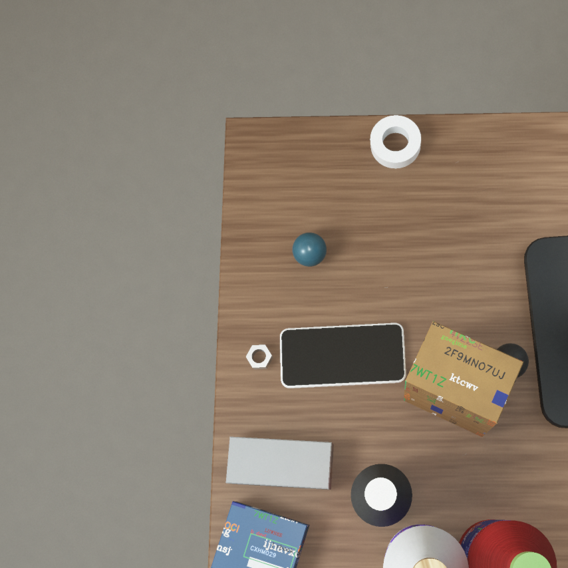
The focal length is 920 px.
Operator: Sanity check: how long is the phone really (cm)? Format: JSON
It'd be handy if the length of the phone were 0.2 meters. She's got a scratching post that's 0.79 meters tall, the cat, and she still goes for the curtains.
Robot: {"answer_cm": 14.1}
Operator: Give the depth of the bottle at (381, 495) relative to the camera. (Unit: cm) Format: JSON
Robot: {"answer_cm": 86.1}
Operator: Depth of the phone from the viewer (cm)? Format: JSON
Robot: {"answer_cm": 104.4}
